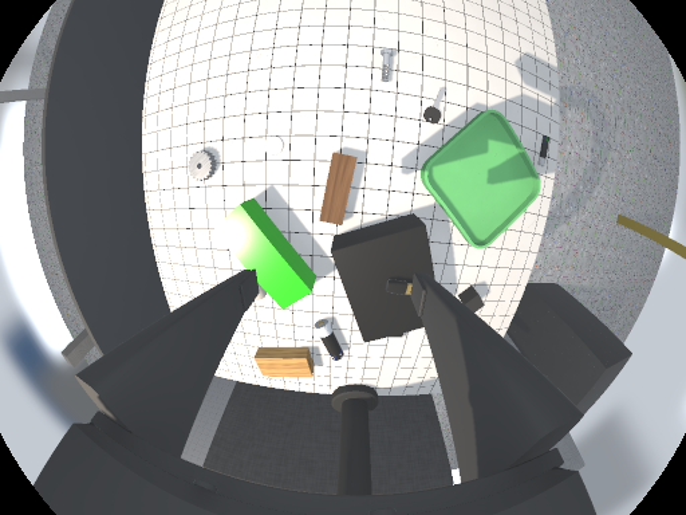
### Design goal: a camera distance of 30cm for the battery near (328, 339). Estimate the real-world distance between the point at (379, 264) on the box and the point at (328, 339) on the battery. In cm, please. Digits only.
14.9

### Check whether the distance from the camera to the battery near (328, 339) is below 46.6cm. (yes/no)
yes

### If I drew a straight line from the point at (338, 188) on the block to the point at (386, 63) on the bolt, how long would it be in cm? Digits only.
15.4

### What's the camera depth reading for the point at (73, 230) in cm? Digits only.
21.3

